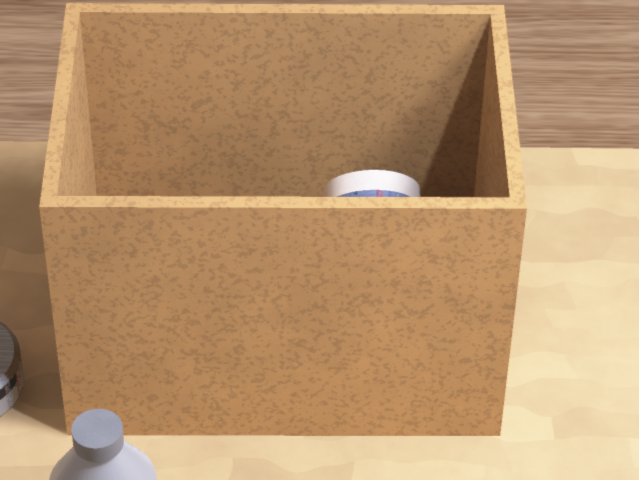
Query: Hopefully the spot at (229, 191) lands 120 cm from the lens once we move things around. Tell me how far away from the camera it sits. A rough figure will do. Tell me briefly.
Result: Estimated at 149 cm.
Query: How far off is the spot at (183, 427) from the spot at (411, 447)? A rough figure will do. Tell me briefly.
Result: I'd say 16 cm.
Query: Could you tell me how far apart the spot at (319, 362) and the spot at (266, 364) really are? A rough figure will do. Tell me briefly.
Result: My estimate is 4 cm.
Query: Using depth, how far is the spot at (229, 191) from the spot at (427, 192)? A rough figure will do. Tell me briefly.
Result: They're about 15 cm apart.
